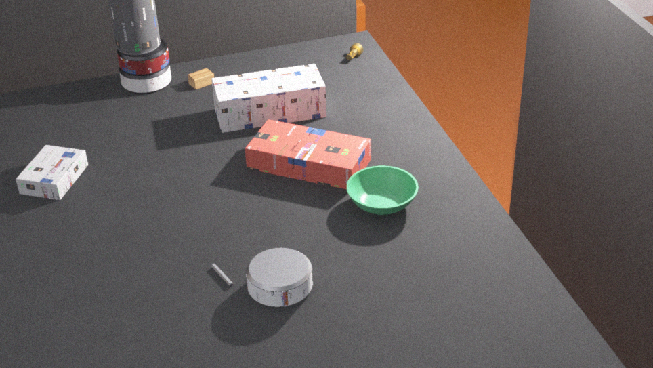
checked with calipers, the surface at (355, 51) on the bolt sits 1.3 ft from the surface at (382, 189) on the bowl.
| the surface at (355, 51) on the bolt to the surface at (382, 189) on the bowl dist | 1.3 ft |
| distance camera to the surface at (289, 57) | 5.9 ft |
